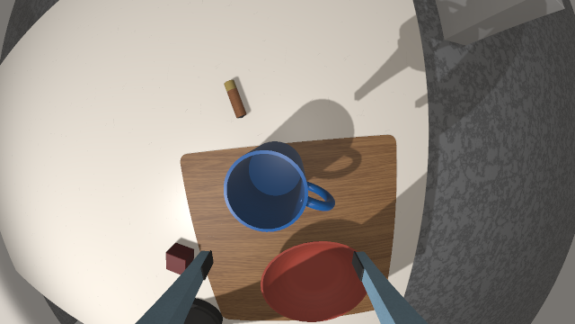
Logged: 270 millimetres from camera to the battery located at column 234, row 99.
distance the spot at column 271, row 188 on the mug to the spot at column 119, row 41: 370 millimetres
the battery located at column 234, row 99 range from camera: 270 millimetres
